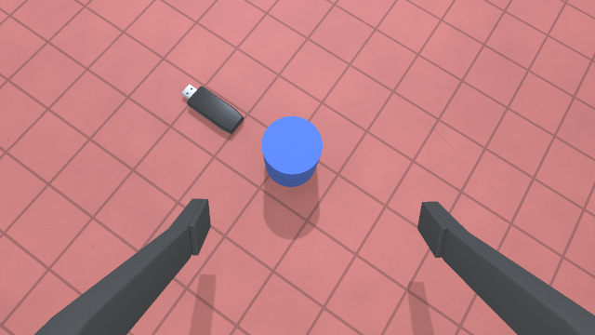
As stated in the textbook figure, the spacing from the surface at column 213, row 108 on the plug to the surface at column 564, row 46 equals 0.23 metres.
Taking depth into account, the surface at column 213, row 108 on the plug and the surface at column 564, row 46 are 0.23 metres apart.
